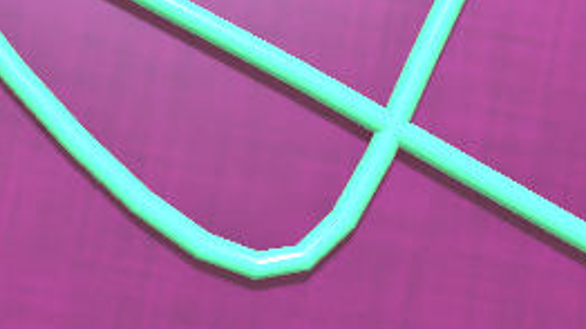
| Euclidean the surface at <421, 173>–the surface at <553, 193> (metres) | 0.016 |
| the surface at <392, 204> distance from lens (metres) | 0.114 |
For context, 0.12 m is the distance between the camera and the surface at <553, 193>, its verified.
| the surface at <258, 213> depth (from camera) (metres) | 0.116 |
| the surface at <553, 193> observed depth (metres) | 0.12 |
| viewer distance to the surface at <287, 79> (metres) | 0.113 |
